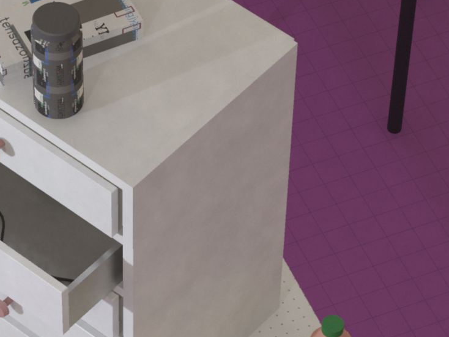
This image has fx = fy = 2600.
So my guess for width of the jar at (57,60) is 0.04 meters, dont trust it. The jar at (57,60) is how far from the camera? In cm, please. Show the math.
Actual size ≈ 6.1 cm
Opposite edges: (32, 61), (82, 59)
Apparent size = sqrt((82 - 32)^2 + (61 - 59)^2) = 50 px
Depth = focal length * actual size / apparent size = 2600 * 6.1 / 50 = 317.2 cm
